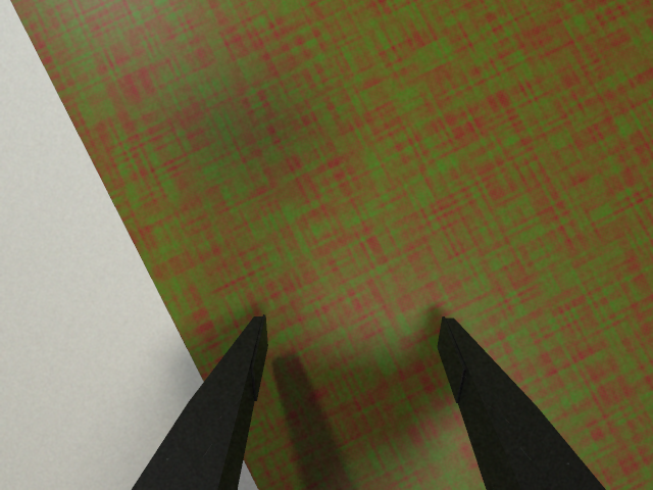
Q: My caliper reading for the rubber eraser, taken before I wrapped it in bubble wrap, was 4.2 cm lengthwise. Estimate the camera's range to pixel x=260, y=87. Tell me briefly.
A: 17.7 cm or so.
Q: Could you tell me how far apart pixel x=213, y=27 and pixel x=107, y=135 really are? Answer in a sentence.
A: My estimate is 6.6 cm.
